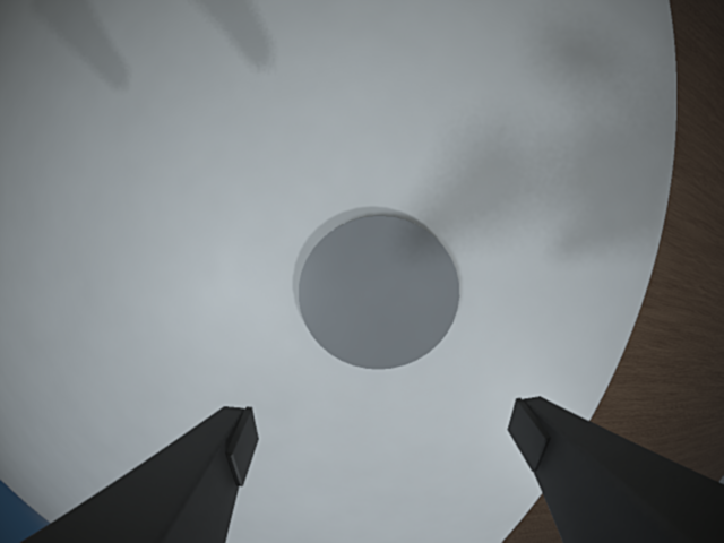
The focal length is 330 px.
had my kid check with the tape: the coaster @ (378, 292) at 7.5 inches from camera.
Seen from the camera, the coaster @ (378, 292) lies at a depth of 7.5 inches.
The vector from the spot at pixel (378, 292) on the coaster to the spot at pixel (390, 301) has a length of 0.4 inches.
